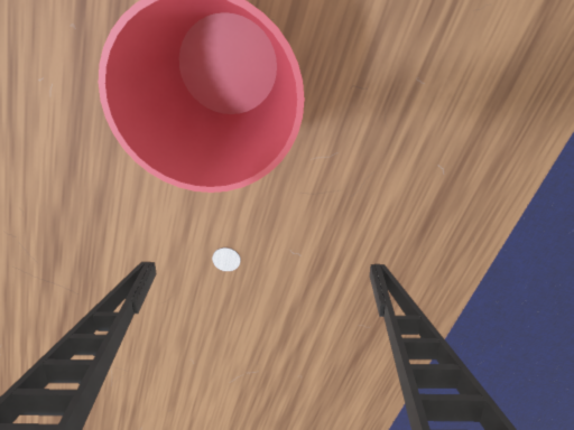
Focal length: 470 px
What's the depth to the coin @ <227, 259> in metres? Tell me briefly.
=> Estimated at 0.343 metres.
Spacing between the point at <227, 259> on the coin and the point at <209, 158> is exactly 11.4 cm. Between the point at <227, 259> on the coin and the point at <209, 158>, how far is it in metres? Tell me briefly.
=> 0.114 metres
